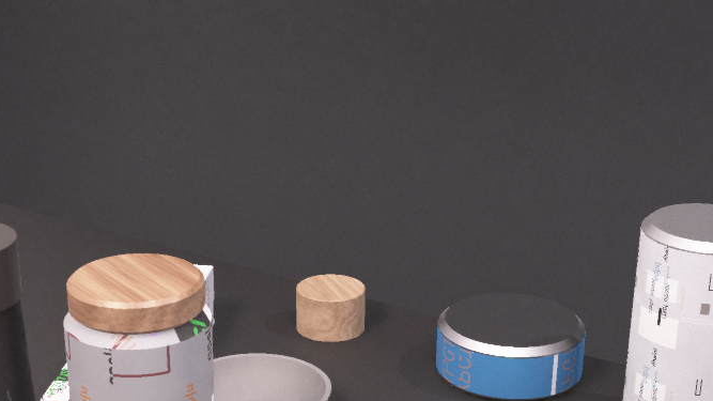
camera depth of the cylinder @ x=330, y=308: 84 centimetres
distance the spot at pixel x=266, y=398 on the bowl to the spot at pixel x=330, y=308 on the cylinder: 9.5 centimetres
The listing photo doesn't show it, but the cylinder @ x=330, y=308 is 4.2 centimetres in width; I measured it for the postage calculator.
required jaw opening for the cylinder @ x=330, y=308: 4.2 centimetres
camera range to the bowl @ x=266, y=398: 77.4 centimetres
